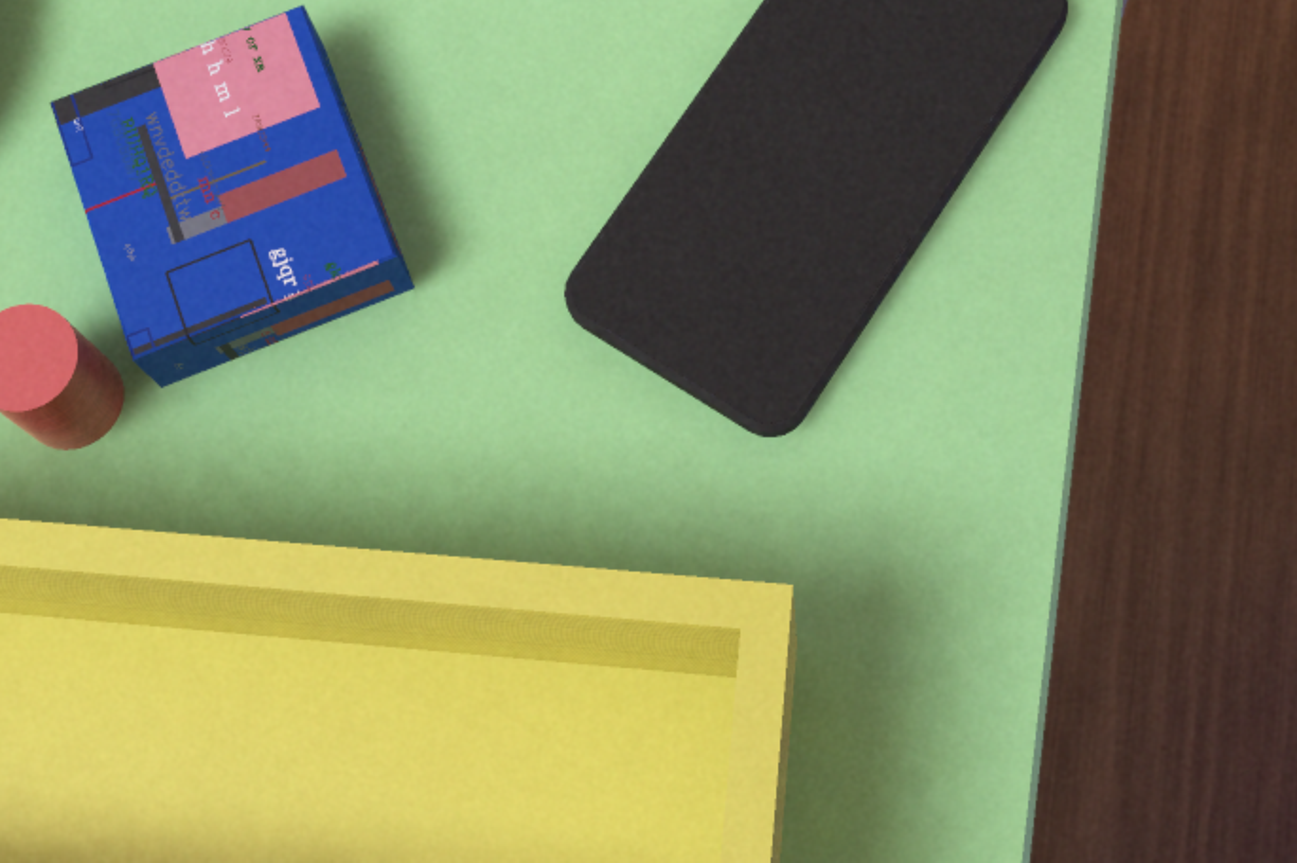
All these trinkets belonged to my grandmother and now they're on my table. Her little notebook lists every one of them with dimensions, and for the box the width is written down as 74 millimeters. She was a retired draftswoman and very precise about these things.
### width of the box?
74 millimeters

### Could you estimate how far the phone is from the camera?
~575 millimeters

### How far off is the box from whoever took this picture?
~564 millimeters

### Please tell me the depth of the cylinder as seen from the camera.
~539 millimeters

